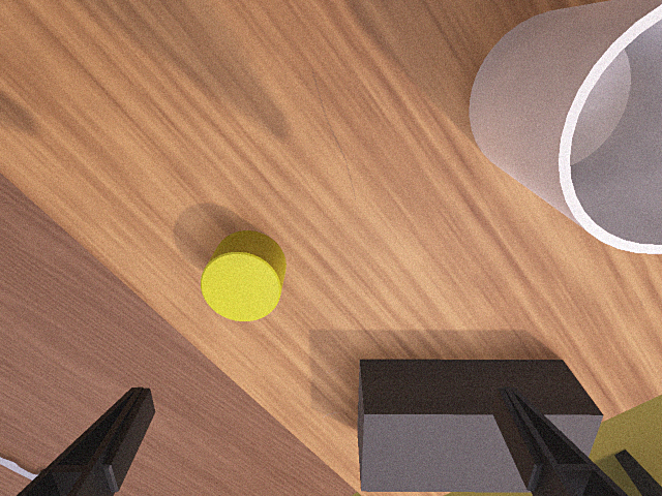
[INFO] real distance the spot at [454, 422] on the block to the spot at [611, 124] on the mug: 0.16 m
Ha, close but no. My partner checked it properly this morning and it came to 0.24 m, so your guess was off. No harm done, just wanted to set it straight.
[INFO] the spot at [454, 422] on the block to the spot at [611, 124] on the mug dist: 0.24 m
